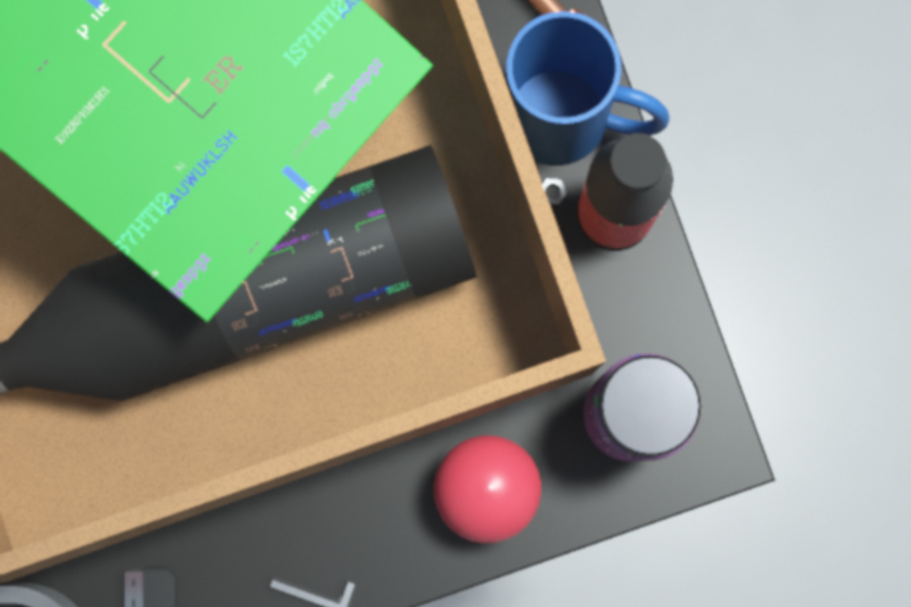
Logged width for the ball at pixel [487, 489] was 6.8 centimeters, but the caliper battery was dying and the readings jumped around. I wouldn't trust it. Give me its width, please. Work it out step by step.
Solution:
Distance ≈ 81.5 cm
Edges: (435, 490), (540, 490)
Size in pixels = 540 - 435 = 105 px
Focal length ≈ 1340 px
Real size = distance · size in pixels / focal length = 81.5 · 105 / 1340 = 6.4 cm
